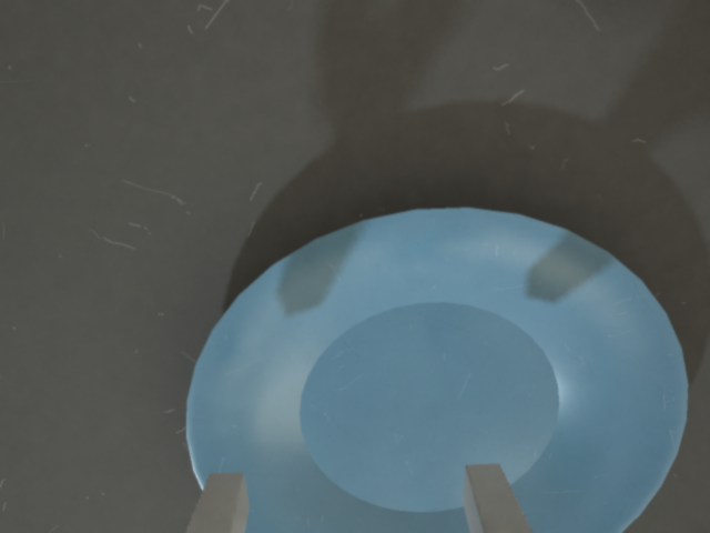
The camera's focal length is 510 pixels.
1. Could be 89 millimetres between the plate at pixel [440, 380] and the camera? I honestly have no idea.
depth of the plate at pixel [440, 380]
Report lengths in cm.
Along the camera's viewing axis, the plate at pixel [440, 380] is 18 centimetres out.
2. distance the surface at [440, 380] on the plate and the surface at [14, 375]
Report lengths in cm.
The direct distance between the surface at [440, 380] on the plate and the surface at [14, 375] works out to 15.2 centimetres.
